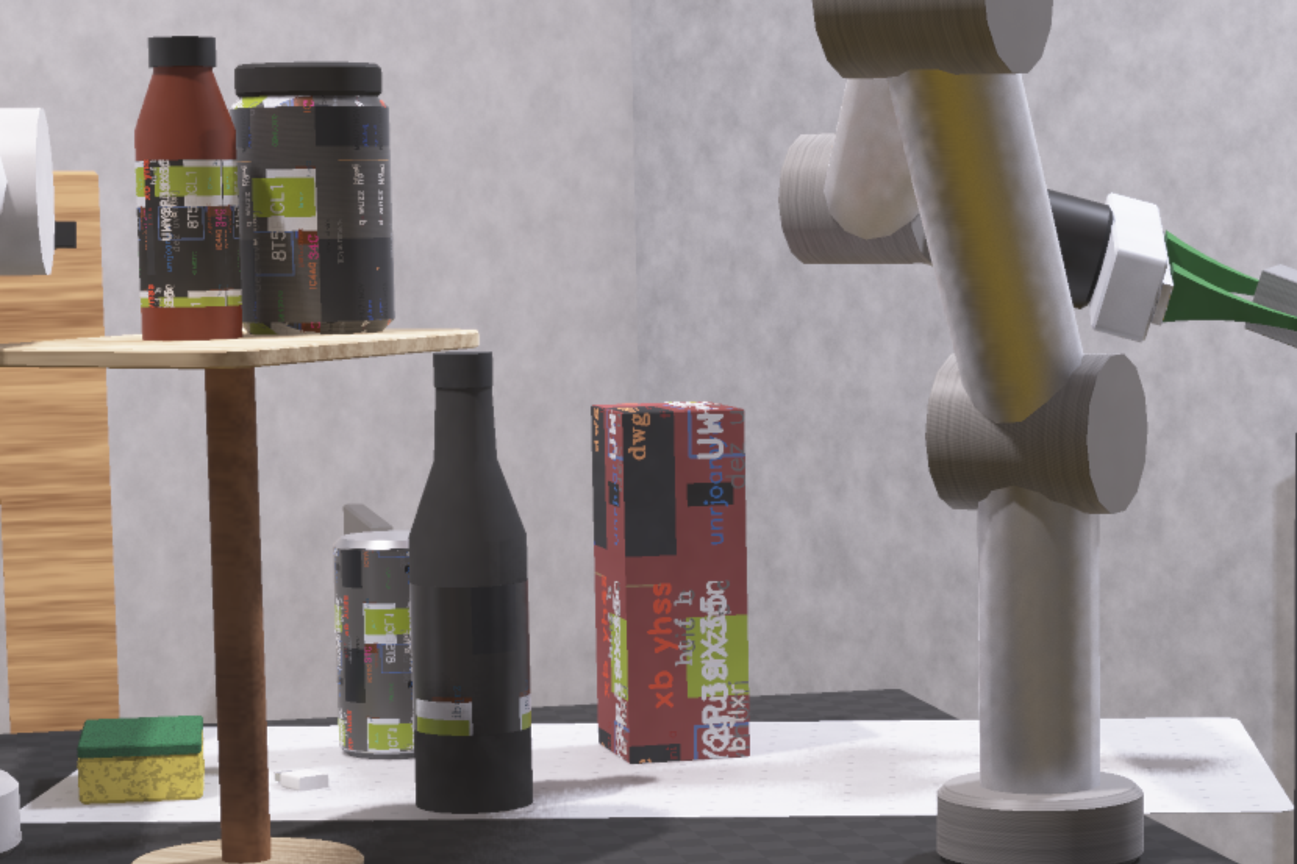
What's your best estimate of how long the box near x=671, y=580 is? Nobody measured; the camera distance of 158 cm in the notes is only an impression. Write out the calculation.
Depth: about 182.6 cm
Edges: (667, 404), (675, 760)
Size in the image = sqrt((675 - 667)^2 + (760 - 404)^2) = 356 px
Focal length: about 3350 px
True size = depth * size in the image / focal length = 182.6 * 356 / 3350 = 19.4 cm
